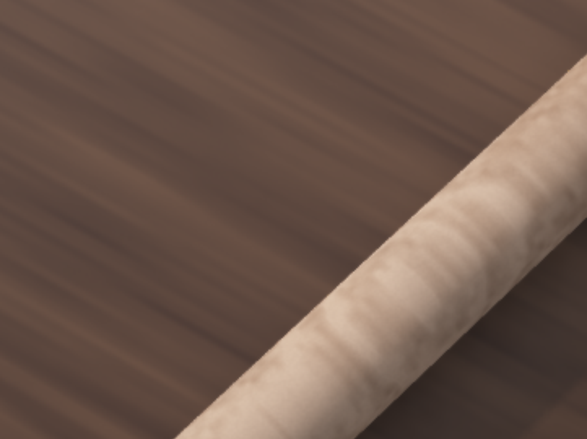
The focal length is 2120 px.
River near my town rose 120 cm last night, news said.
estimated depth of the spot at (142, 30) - 46.6 cm.
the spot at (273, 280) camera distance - 45.2 cm.
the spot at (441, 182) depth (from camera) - 46 cm.
